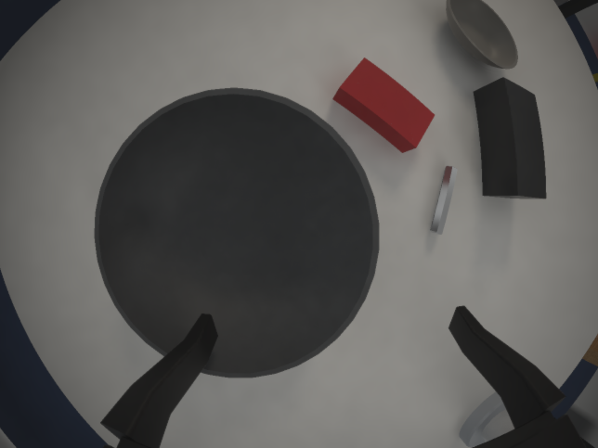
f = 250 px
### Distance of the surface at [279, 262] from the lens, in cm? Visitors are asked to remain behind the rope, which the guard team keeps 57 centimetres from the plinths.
The scene depth at the surface at [279, 262] is 14.2 centimetres.

